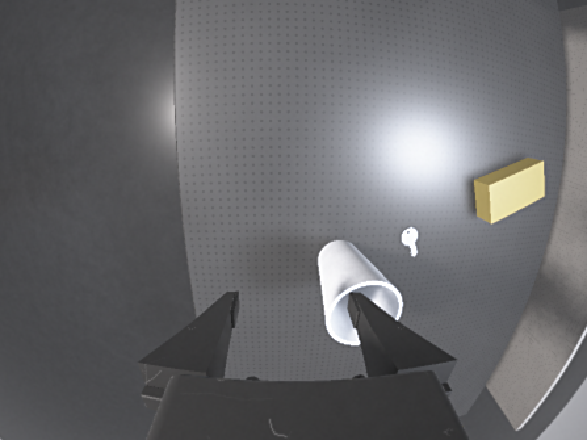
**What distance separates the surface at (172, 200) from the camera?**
39.9 in

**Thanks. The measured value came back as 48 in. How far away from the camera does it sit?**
48 in

